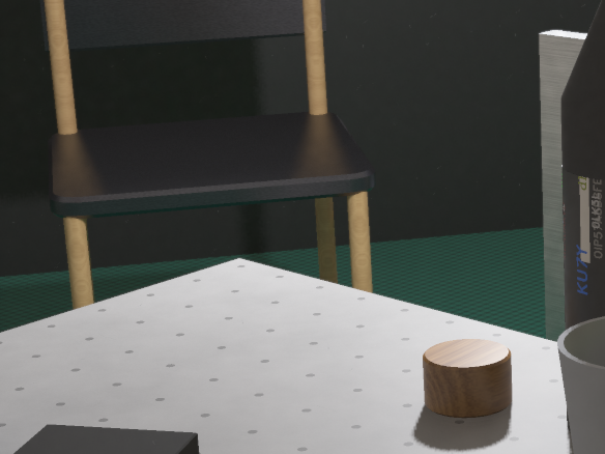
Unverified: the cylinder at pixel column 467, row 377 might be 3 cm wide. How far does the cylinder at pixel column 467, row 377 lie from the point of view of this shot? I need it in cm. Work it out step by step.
Physical span ≈ 5.0 cm
Endpoints: (424, 378), (511, 378)
Span in the image = 511 - 424 = 87 px
Focal length ≈ 1920 px
Distance = focal length · physical span / span in the image = 1920 · 5.0 / 87 = 110.3 cm
